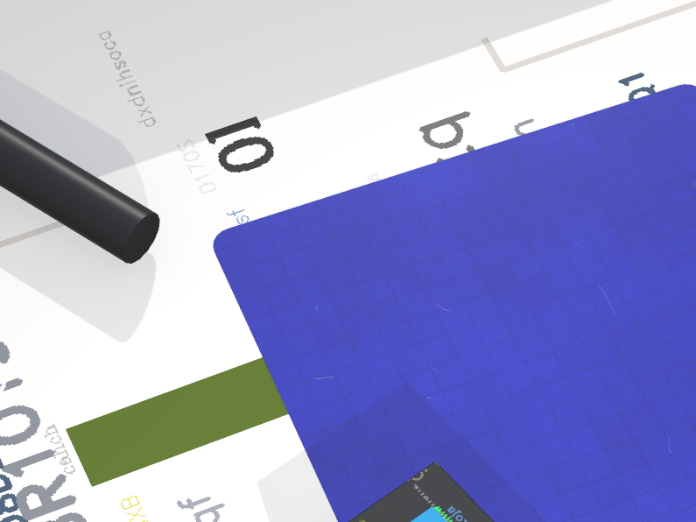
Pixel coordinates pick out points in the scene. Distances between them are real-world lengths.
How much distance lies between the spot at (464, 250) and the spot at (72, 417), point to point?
0.19 m
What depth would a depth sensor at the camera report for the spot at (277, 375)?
1.31 m
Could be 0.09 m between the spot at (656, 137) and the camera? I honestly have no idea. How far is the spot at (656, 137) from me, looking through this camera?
1.38 m
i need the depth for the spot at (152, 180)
1.37 m
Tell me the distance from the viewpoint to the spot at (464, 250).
1.35 m
